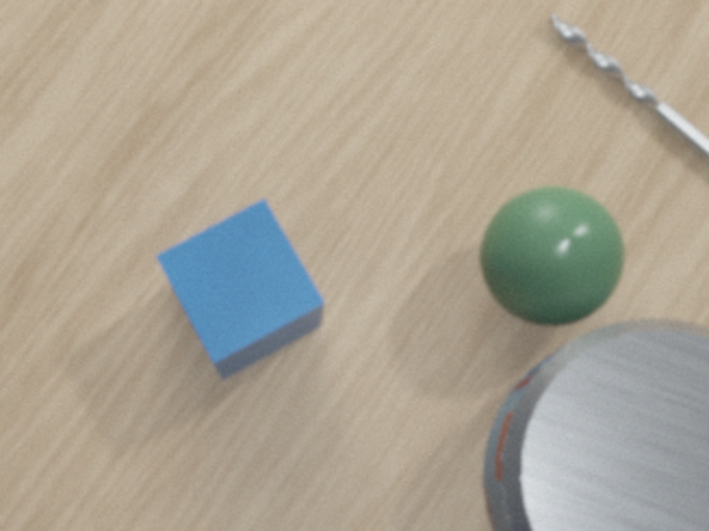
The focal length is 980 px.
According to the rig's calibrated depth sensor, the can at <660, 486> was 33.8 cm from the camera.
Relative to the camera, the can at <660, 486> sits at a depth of 33.8 cm.
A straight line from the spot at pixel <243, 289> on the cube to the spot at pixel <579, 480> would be 13.3 cm long.
